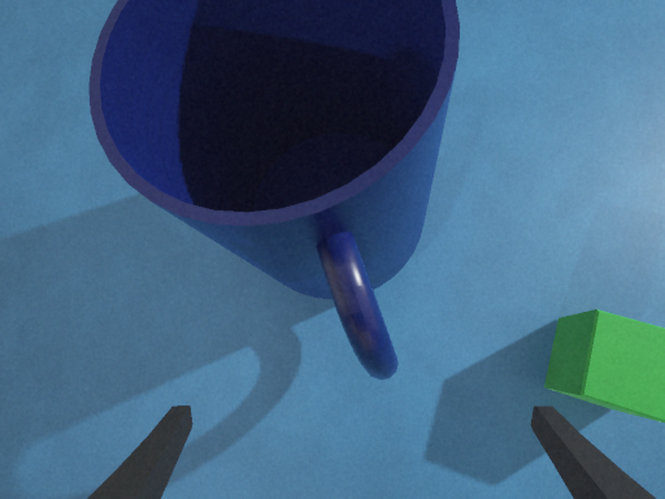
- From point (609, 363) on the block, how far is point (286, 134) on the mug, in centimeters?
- About 16.4 cm
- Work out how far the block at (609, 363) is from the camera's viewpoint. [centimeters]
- About 13.5 cm
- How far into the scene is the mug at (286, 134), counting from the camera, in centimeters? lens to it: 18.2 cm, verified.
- 18.2 cm
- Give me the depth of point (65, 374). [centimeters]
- About 18.5 cm
